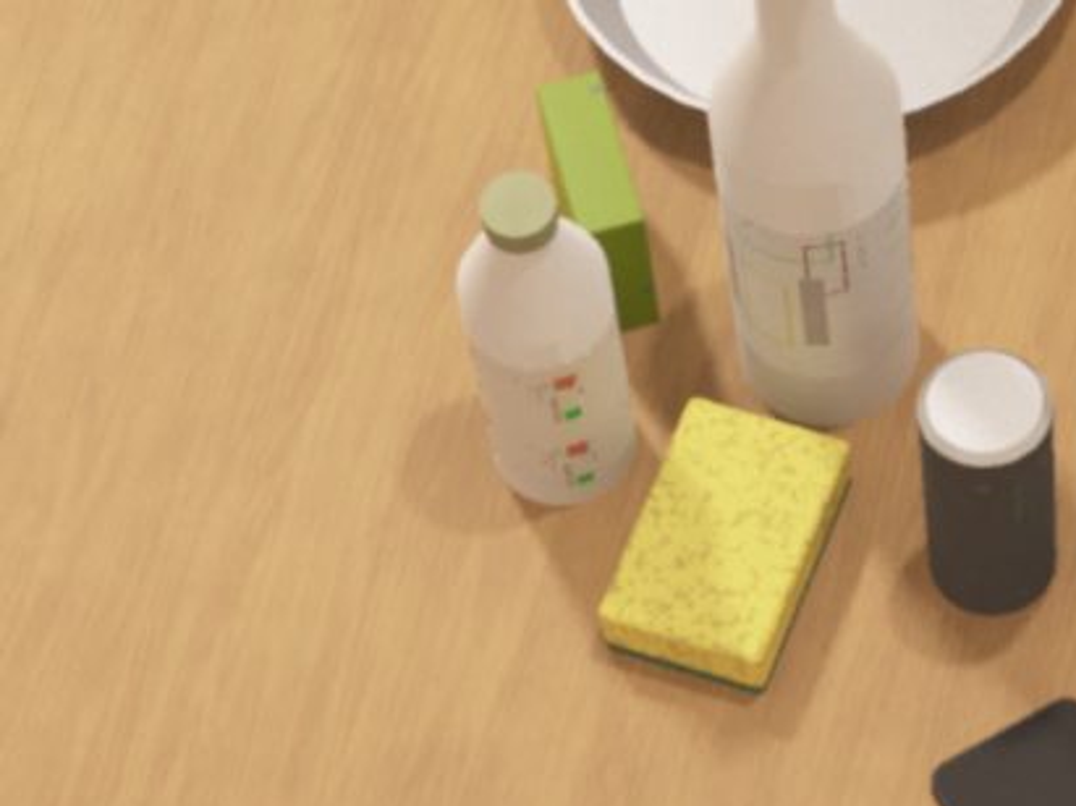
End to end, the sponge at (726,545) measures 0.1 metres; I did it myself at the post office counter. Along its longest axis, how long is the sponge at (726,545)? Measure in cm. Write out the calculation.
Physical size ≈ 10.0 cm, as given
There's nothing to calculate: the length is 10.0 cm.
